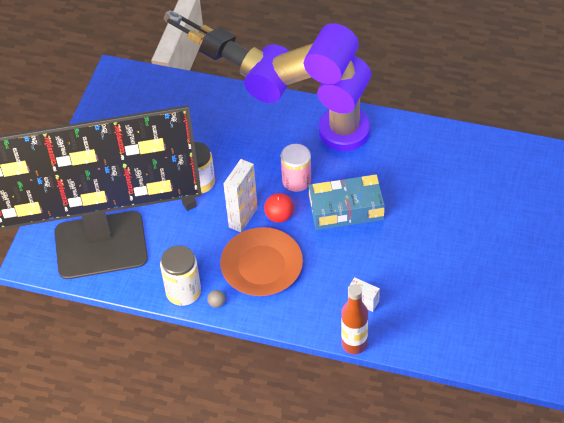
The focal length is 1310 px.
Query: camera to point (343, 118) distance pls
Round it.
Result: I'd say 3.3 meters.
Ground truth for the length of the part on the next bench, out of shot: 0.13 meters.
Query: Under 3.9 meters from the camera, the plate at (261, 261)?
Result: yep
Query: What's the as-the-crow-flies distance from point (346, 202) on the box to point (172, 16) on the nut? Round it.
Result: About 0.7 meters apart.
